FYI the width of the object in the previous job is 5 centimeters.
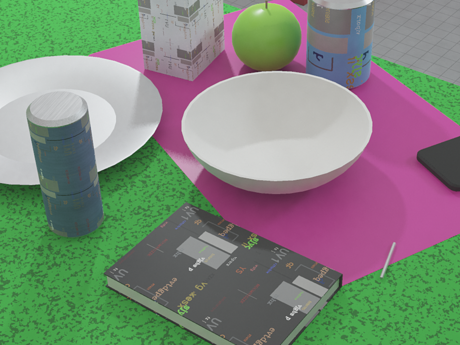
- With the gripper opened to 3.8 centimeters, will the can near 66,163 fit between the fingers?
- No
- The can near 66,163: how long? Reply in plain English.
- The span of the can near 66,163 along its longest direction is 13.9 centimeters.
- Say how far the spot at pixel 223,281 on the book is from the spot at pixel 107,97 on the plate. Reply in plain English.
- The straight-line distance between the spot at pixel 223,281 on the book and the spot at pixel 107,97 on the plate is 33.5 centimeters.
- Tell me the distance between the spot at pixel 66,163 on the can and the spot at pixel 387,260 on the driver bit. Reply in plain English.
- As the crow flies, the spot at pixel 66,163 on the can to the spot at pixel 387,260 on the driver bit is 29.6 centimeters.
